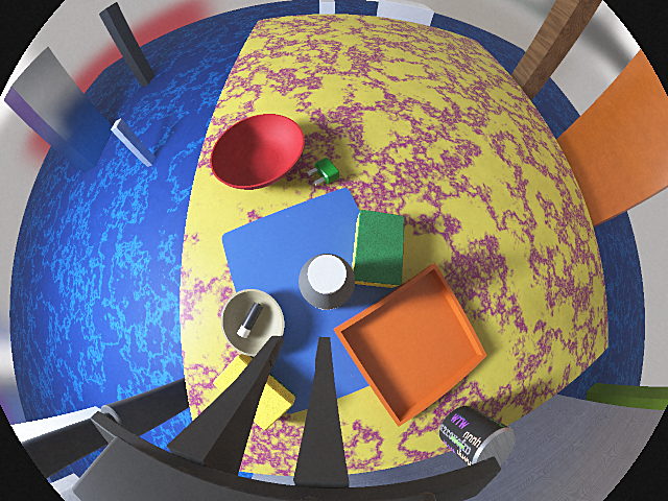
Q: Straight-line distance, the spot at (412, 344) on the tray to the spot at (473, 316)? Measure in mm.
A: 115 millimetres
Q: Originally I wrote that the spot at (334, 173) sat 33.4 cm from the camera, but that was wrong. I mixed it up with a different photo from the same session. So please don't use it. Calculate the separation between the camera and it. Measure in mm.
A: 341 millimetres
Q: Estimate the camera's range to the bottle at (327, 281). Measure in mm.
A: 175 millimetres
